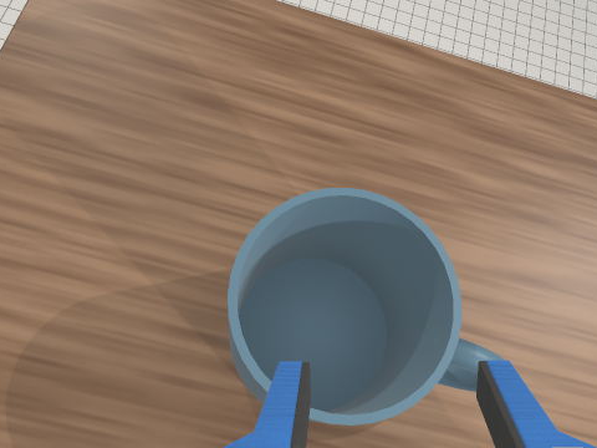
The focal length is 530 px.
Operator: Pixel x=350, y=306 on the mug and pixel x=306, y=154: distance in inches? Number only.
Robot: 3.4
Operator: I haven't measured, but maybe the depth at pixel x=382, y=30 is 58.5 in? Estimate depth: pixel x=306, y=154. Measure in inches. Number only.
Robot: 11.3
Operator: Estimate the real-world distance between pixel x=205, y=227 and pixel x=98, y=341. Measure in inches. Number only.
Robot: 2.8
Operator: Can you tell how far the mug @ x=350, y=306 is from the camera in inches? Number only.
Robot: 10.1
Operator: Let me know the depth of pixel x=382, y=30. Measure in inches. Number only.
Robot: 53.5
